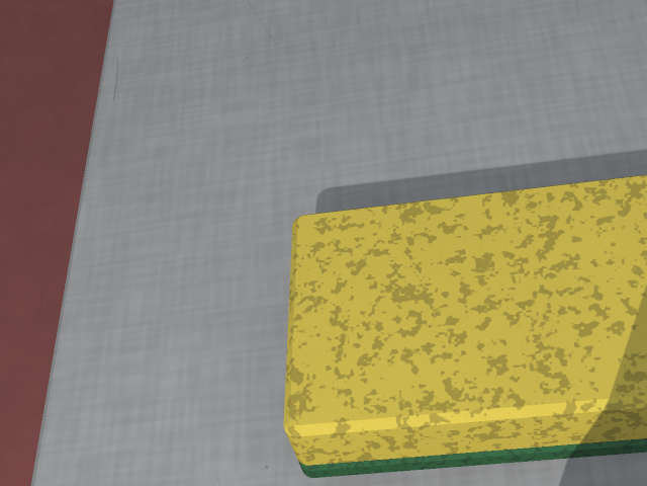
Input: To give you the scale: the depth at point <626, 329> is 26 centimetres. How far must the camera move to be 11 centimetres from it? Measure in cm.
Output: 15 centimetres
